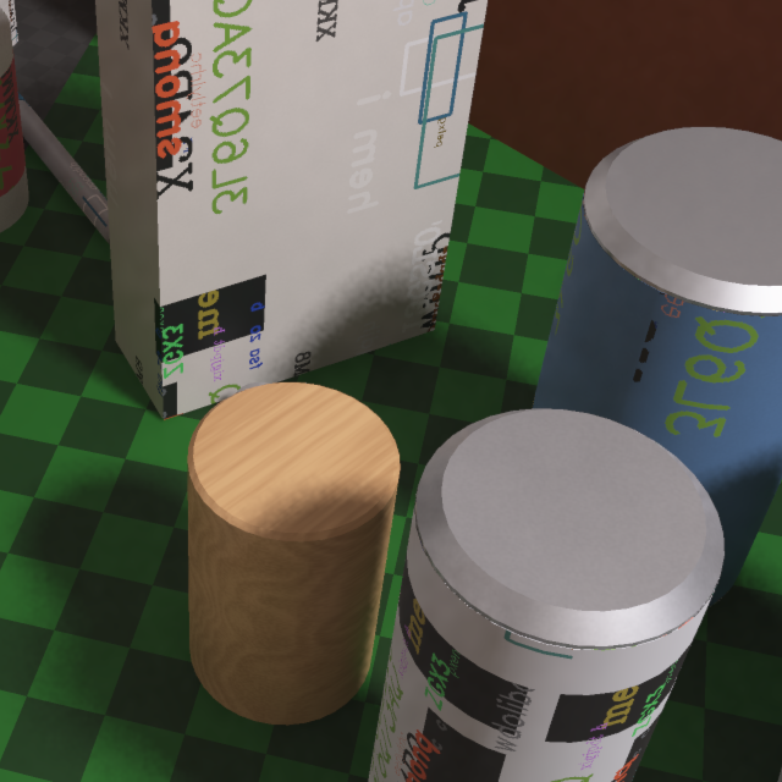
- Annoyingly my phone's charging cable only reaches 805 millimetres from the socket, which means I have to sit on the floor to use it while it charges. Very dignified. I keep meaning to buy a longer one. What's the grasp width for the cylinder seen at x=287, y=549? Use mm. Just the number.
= 47
